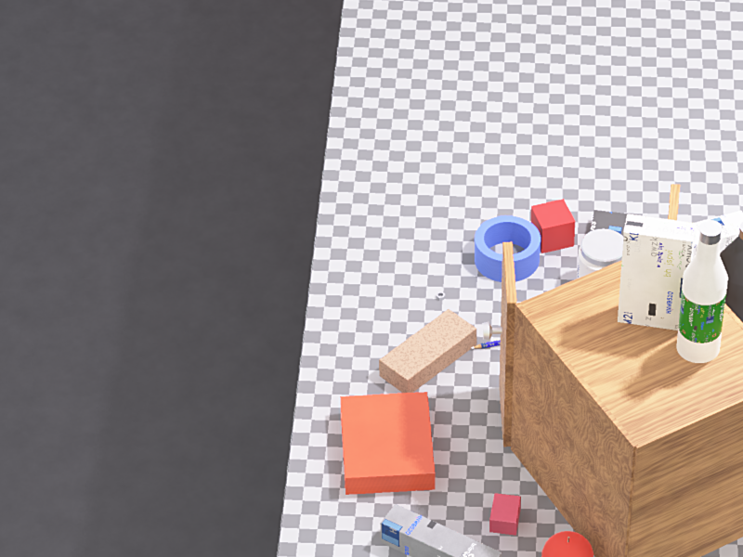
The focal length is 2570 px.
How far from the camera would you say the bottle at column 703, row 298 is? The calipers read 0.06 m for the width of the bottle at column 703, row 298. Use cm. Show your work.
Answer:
Actual size: about 6.0 cm (given)
Edge pixels: (681, 289), (726, 293)
Apparent size = sqrt((726 - 681)^2 + (293 - 289)^2) = 45 px
Depth = focal length * actual size / apparent size = 2570 * 6.0 / 45 = 342.7 cm
